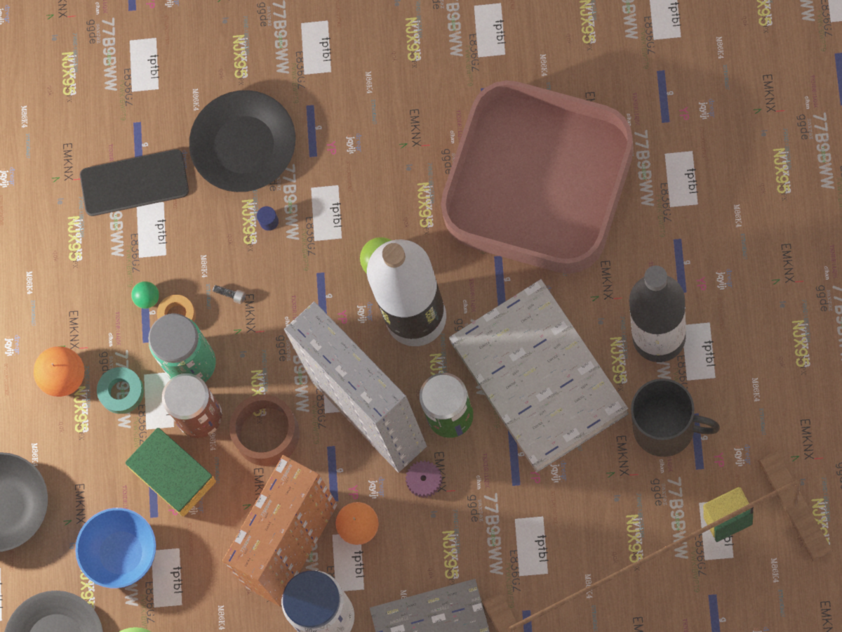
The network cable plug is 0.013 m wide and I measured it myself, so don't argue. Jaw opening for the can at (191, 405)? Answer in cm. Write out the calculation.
Distance ≈ 391.5 cm
Endpoints: (173, 419), (210, 392)
Size in pixels = sqrt((210 - 173)^2 + (419 - 392)^2) = 46 px
Focal length ≈ 2810 px
Physical size = distance * size in pixels / focal length = 391.5 * 46 / 2810 = 6.4 cm
